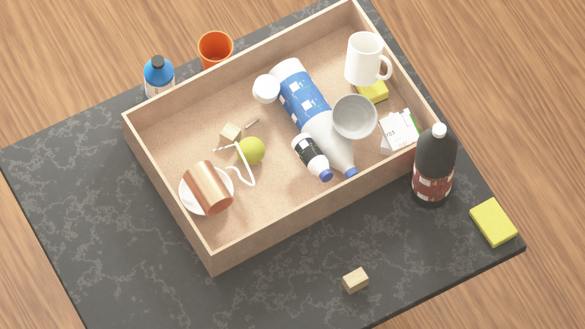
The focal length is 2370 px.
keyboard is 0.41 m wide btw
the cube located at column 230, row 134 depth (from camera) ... 5.32 m
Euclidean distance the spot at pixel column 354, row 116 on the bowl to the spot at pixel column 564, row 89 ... 1.19 m
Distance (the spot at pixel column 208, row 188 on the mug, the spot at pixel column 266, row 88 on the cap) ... 0.29 m
